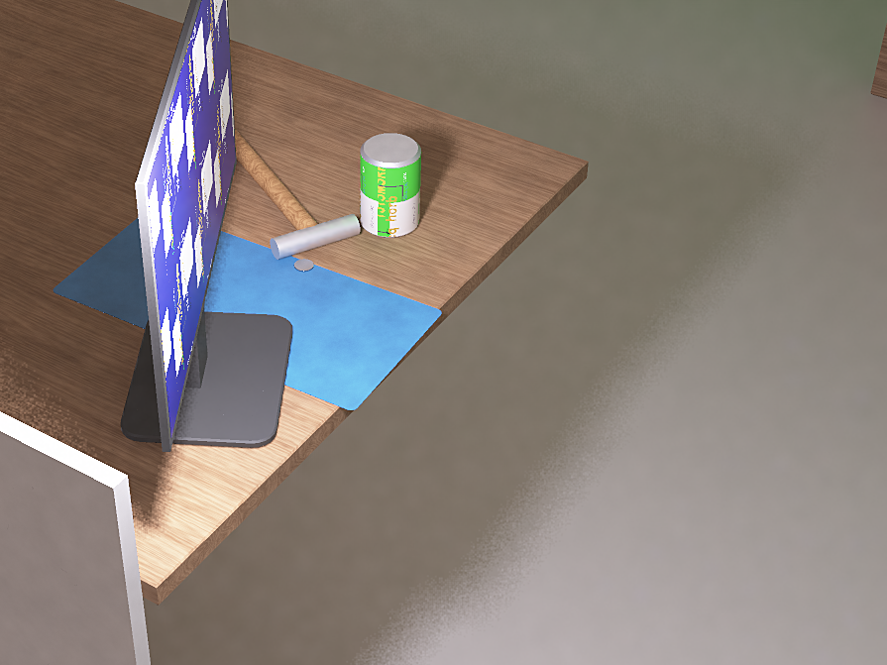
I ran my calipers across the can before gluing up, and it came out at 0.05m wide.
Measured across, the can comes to 0.05m.
